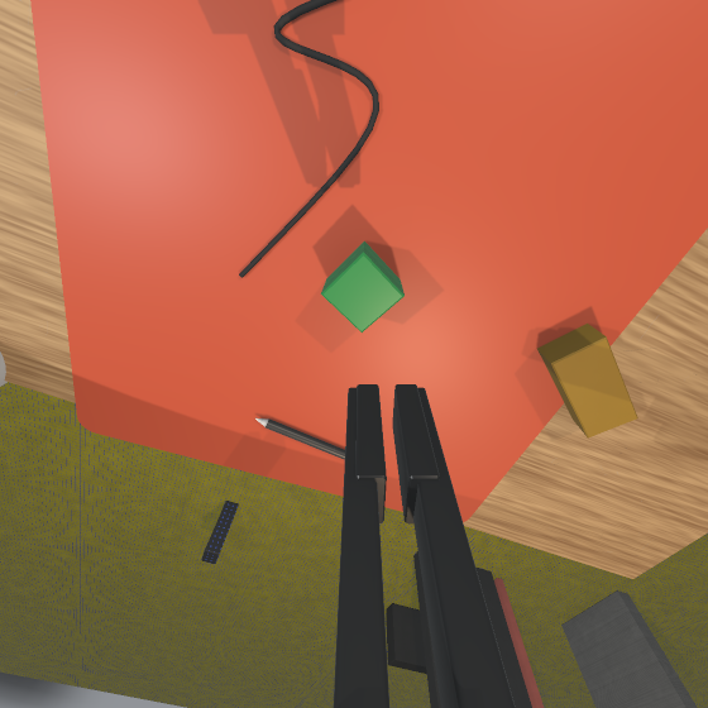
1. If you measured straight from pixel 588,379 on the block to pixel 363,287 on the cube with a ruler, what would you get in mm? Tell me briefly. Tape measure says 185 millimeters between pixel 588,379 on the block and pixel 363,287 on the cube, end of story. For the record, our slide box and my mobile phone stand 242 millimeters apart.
I get 185 millimeters.
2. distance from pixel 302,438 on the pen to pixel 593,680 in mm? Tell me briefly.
2753 millimeters
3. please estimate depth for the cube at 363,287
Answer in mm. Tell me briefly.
Depth: 208 millimeters.
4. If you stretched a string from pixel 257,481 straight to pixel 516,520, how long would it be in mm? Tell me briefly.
1458 millimeters
